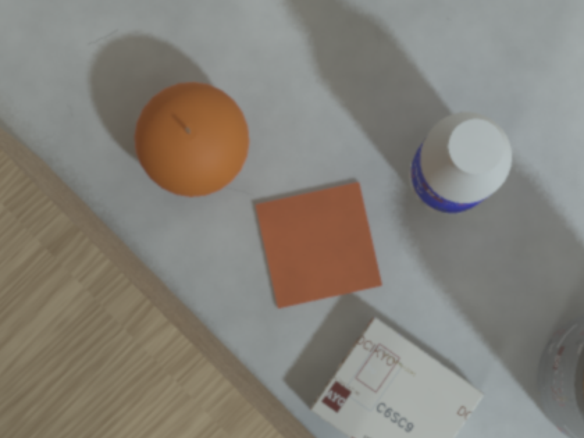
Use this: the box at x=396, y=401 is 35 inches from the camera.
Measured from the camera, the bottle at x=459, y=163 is 31.2 inches away.
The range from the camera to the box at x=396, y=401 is 35 inches.
